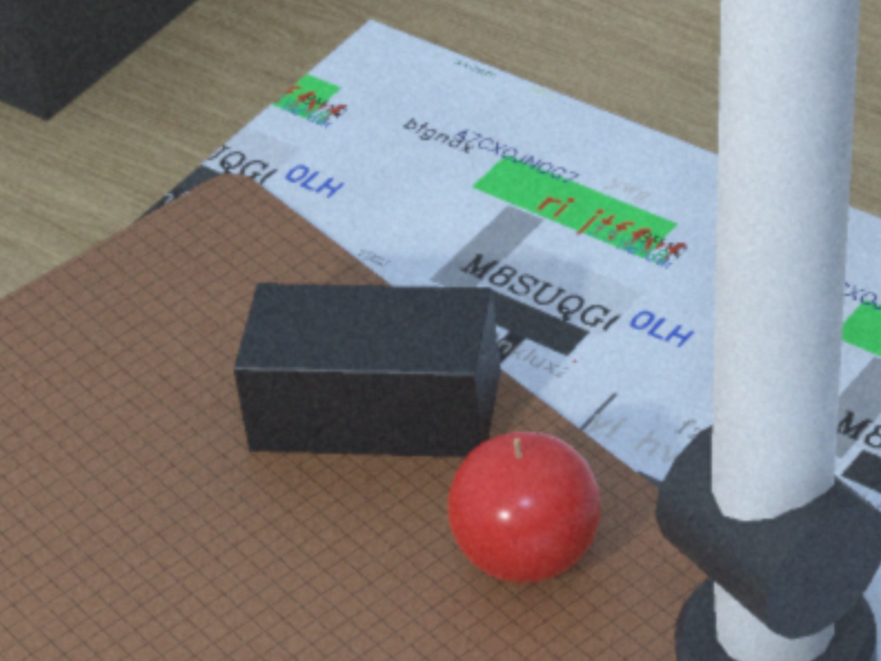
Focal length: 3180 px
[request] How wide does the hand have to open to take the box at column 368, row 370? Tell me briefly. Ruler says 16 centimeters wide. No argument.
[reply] 16 centimeters wide.
